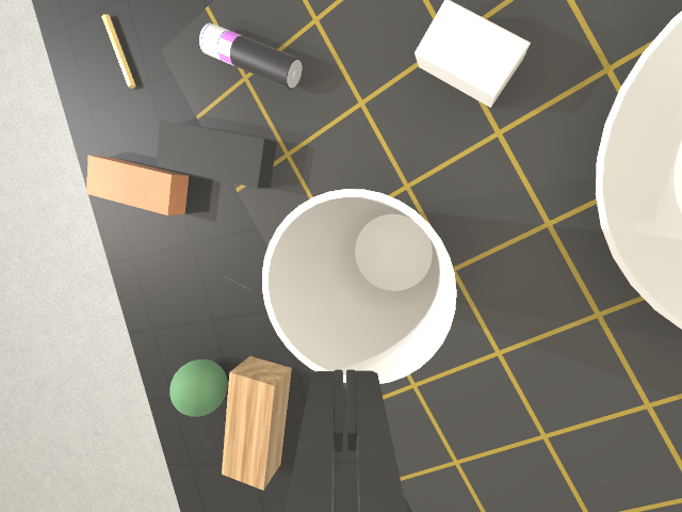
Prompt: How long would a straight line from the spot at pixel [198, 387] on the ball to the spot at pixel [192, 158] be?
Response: roughly 6.1 inches

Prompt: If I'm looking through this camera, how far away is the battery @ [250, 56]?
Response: roughly 9 inches

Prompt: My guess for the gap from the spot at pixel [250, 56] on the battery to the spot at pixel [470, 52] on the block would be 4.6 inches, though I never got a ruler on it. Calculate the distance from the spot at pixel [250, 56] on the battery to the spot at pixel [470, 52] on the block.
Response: roughly 5 inches

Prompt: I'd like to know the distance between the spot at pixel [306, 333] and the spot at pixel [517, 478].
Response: roughly 7.1 inches

